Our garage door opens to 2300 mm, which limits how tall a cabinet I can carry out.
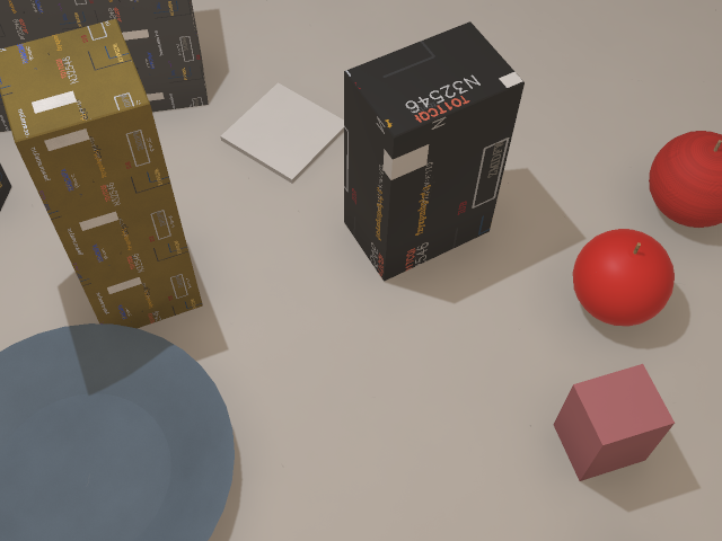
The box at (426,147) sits 564 mm from the camera.
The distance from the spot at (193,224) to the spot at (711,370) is 396 mm.
